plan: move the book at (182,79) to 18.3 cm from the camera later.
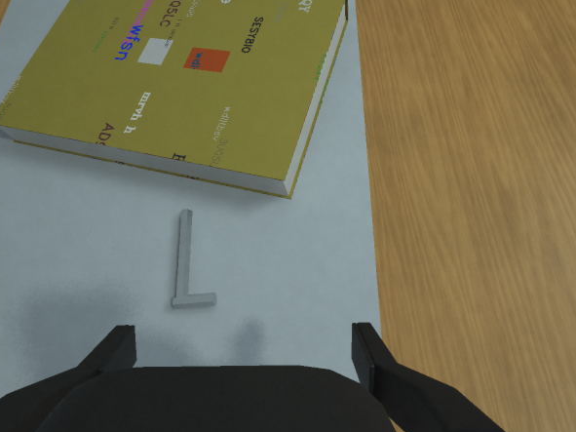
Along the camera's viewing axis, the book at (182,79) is 30.2 cm out.
